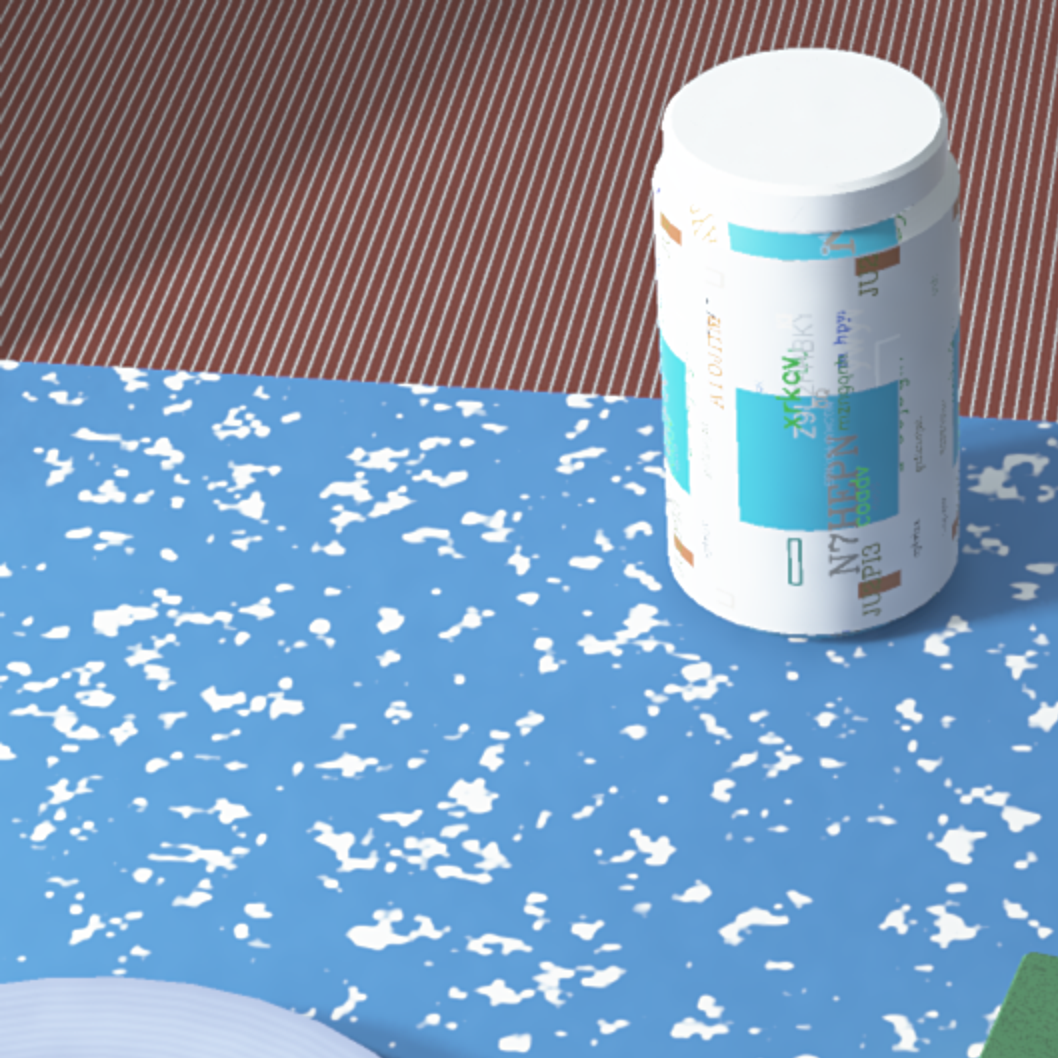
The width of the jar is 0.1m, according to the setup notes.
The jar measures 0.1m across.
